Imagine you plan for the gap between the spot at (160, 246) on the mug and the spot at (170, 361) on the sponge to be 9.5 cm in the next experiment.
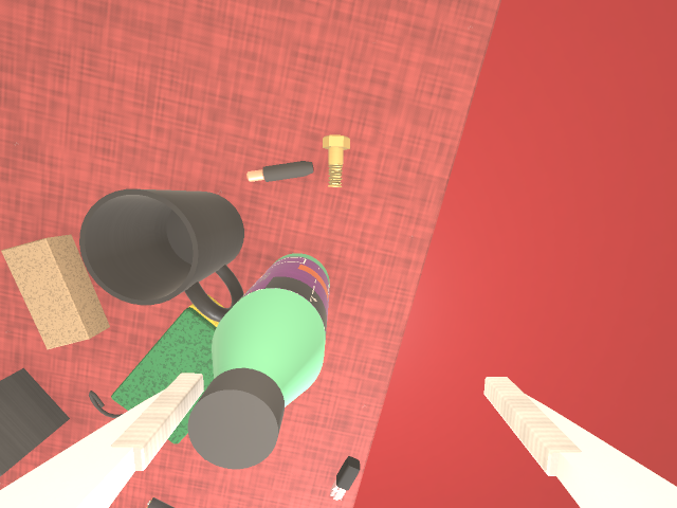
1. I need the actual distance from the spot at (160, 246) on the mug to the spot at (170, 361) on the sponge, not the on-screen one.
about 9.1 cm
